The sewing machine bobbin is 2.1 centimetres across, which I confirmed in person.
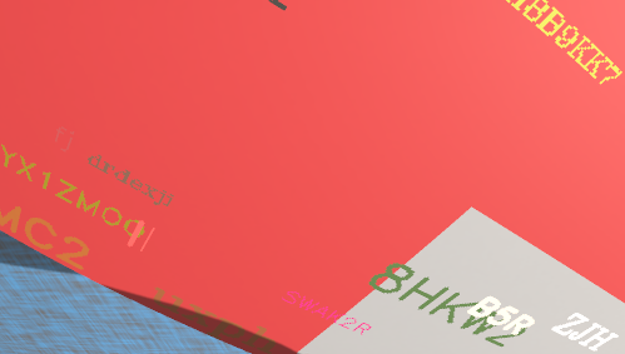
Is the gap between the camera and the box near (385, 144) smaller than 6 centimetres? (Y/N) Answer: Y
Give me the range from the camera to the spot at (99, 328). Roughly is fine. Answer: about 18 centimetres
